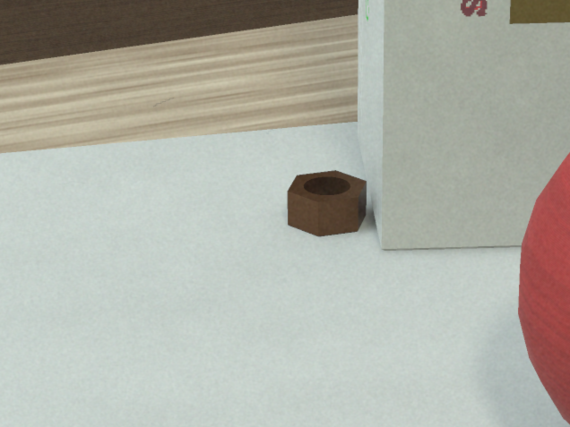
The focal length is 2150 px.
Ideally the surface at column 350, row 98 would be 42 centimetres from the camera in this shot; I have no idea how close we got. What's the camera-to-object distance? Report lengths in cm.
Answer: approximately 55.4 centimetres
